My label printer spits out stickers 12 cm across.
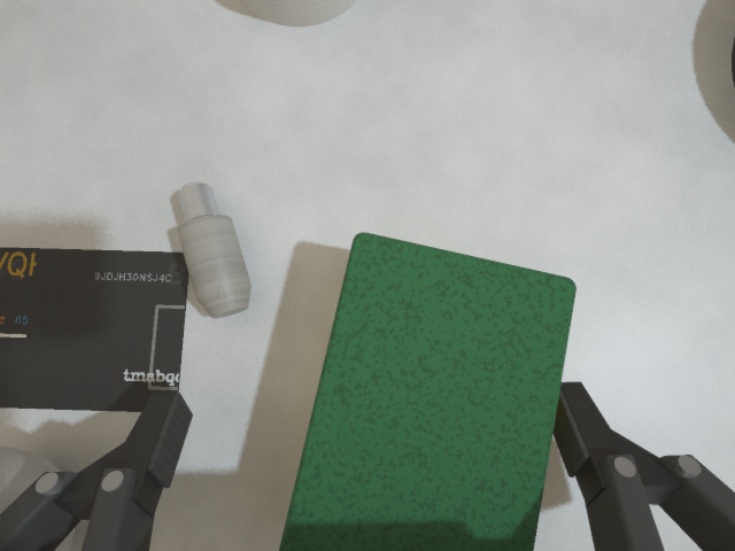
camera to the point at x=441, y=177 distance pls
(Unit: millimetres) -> 146 millimetres
